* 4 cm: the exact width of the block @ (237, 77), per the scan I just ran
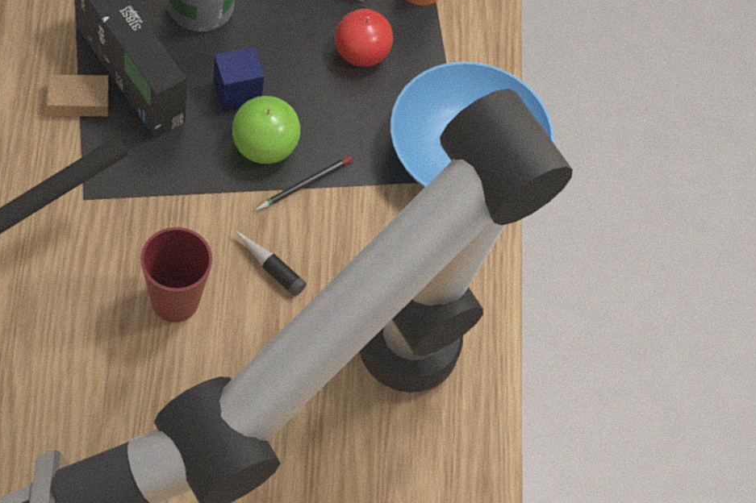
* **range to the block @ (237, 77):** 133 cm
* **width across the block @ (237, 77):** 4 cm
